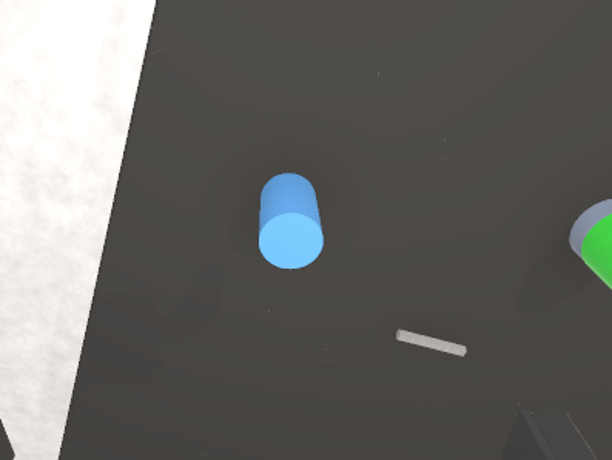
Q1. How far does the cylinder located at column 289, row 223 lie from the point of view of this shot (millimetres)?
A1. Roughly 265 millimetres

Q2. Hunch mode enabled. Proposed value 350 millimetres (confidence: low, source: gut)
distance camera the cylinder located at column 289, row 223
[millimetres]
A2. Roughly 265 millimetres

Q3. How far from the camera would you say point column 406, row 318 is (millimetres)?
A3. Roughly 370 millimetres

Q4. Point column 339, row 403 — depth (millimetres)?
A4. Roughly 409 millimetres

